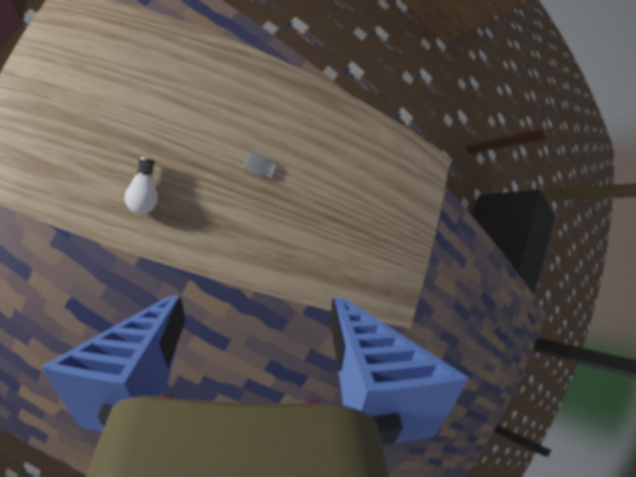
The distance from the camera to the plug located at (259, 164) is 31.7 centimetres.
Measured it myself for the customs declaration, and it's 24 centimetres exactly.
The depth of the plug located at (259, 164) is 24 centimetres.
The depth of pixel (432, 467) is 35.9 centimetres.
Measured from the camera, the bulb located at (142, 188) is 18.9 centimetres away.
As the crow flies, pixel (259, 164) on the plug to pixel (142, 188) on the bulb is 9 centimetres.
